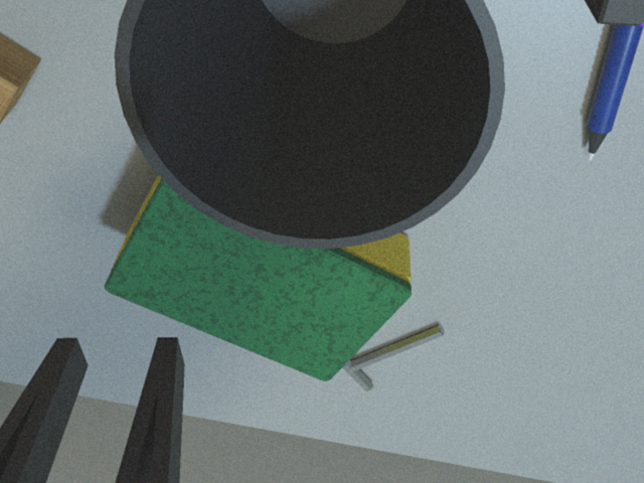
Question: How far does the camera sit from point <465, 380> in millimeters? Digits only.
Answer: 349

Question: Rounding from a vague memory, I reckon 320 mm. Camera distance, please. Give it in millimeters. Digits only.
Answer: 349

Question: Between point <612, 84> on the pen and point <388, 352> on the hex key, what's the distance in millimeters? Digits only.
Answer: 160

